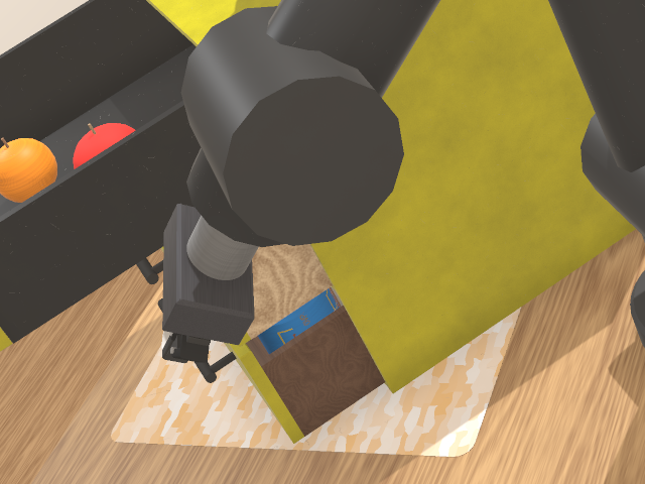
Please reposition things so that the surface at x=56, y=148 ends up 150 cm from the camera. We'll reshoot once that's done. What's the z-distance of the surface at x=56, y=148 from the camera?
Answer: The depth is 121.3 cm.
